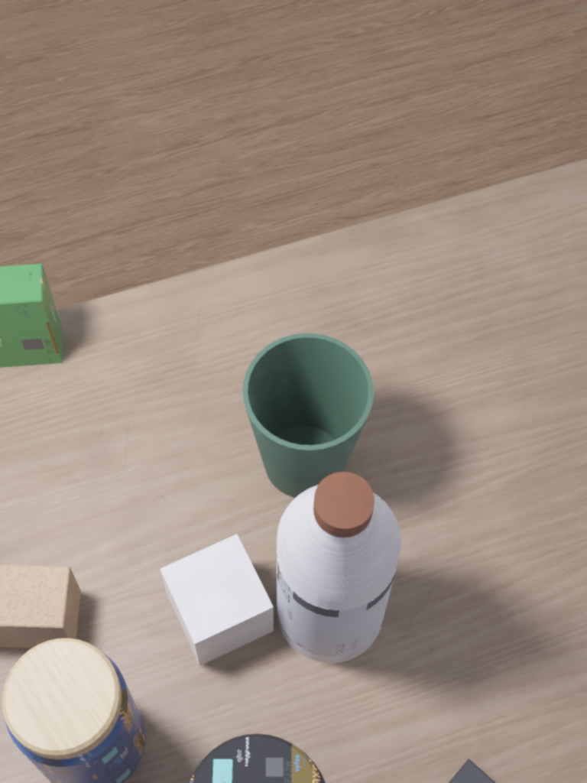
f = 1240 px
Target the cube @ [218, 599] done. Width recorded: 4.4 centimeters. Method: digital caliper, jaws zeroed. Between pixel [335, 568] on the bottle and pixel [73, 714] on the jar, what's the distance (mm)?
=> 124
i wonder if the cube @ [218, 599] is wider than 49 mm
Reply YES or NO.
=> NO
